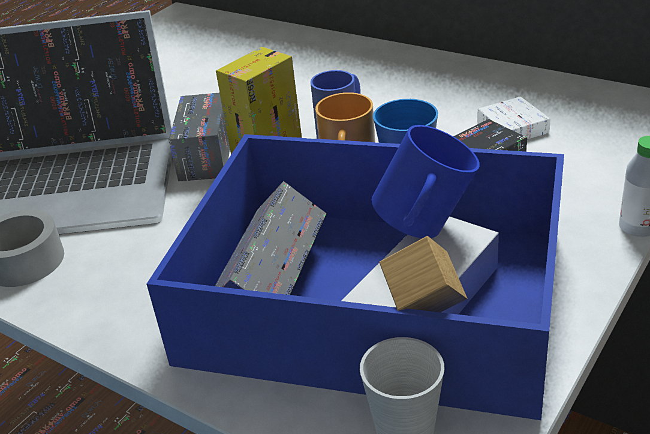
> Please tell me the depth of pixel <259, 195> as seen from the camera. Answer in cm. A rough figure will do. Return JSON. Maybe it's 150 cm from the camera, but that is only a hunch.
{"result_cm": 113}
